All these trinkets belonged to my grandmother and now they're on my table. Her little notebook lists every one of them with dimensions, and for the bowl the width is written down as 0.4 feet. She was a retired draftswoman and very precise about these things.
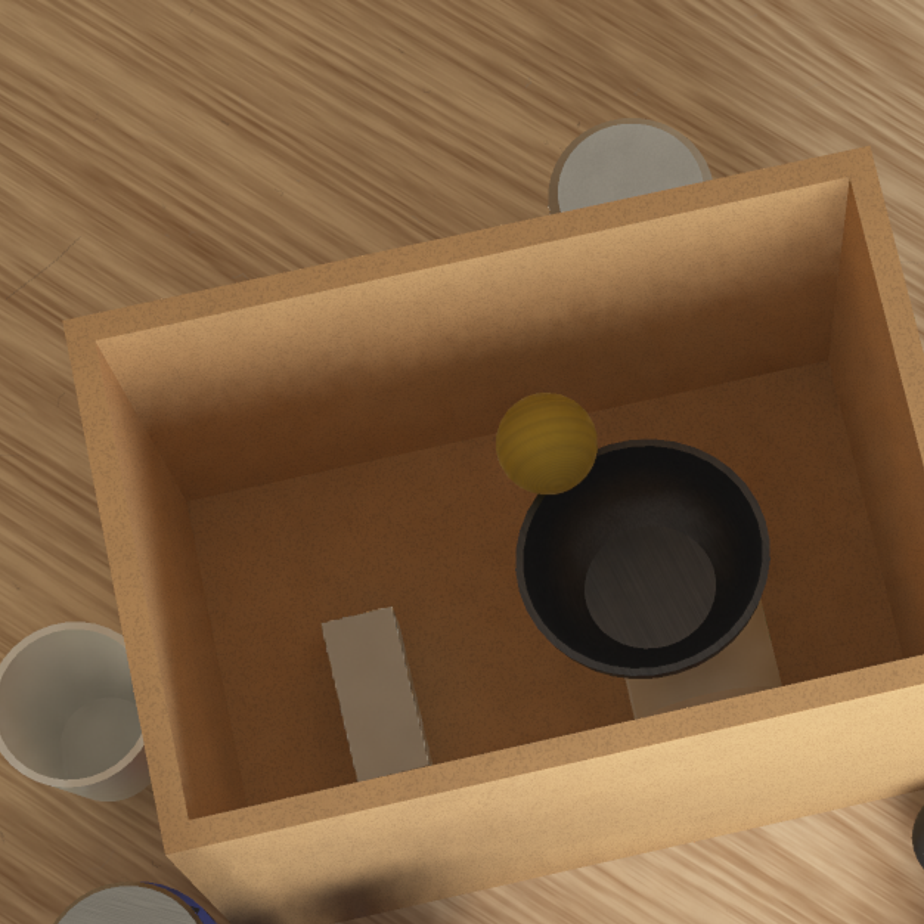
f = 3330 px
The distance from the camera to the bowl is 5.4 feet.
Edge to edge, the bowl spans 0.4 feet.
